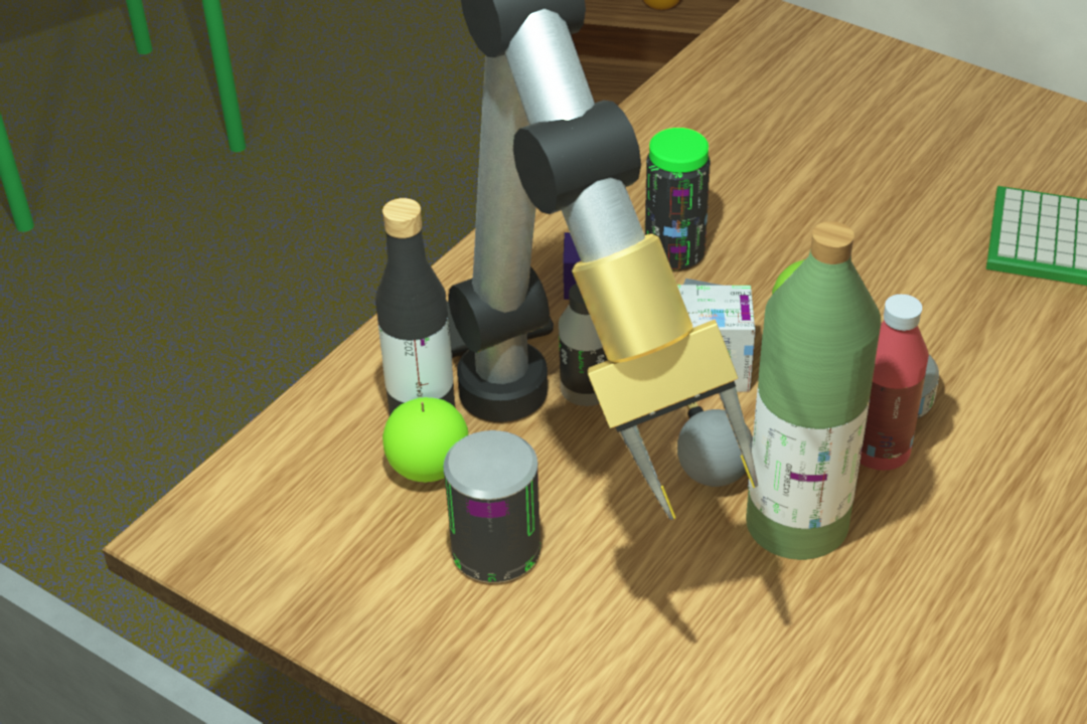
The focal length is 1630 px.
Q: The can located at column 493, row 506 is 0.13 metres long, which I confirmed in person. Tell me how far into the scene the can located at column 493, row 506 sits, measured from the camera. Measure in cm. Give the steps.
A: Physical size ~ 13.0 cm, as given
Edge pixels: (489, 430), (495, 582)
Size in the image = sqrt((495 - 489)**2 + (582 - 430)**2) = 152 px
Distance = focal length * physical size / size in the image = 1630 * 13.0 / 152 = 139.4 cm
